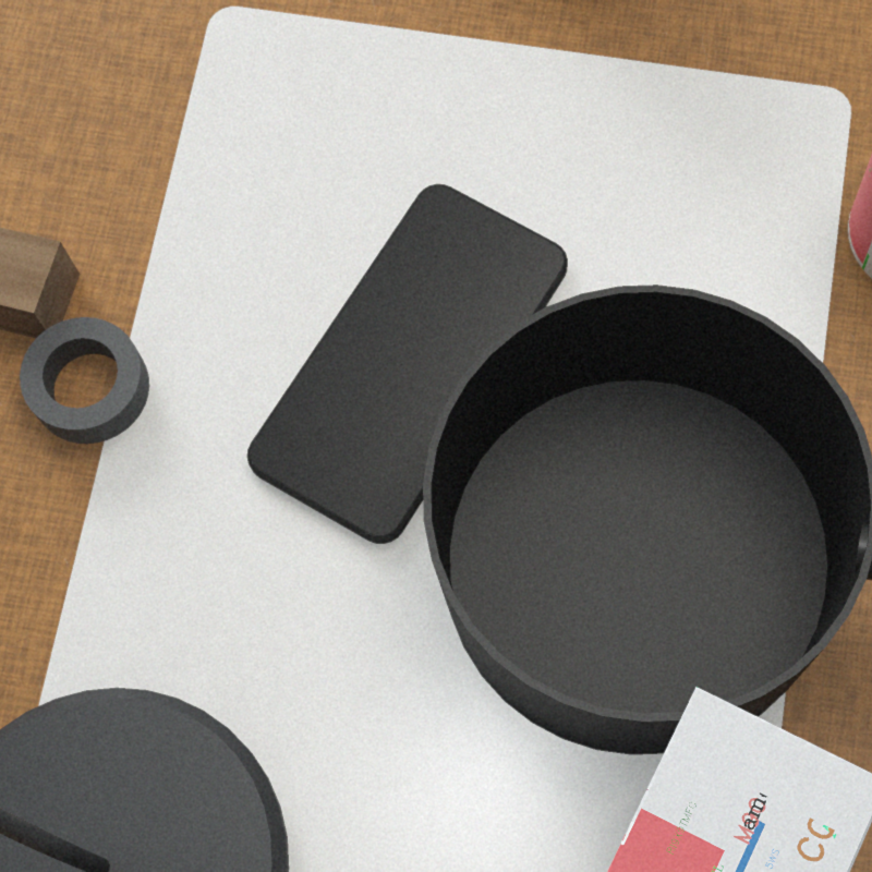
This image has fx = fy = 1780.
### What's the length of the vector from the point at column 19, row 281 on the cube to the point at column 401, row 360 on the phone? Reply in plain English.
roughly 16.6 cm

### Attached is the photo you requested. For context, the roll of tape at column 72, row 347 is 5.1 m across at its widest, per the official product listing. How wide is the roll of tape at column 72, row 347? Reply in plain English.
5.1 m can't be right. It looks like about 5.1 cm.

